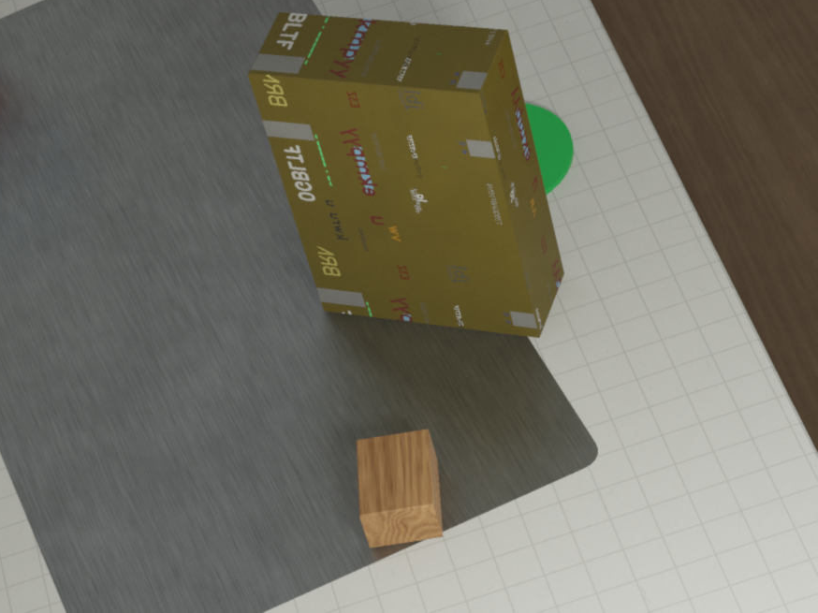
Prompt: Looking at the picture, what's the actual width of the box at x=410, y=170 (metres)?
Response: The box at x=410, y=170 measures 0.16 meters across.

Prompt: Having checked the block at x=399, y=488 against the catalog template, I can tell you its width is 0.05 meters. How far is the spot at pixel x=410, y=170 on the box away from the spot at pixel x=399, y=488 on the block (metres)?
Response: Measured in 3D, the distance from the spot at pixel x=410, y=170 on the box to the spot at pixel x=399, y=488 on the block is 0.2 meters.

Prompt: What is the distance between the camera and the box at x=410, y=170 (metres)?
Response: The range from the camera to the box at x=410, y=170 is 1.79 meters.

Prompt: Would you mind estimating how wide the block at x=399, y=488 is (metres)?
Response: The width across the block at x=399, y=488 works out to 0.05 meters.

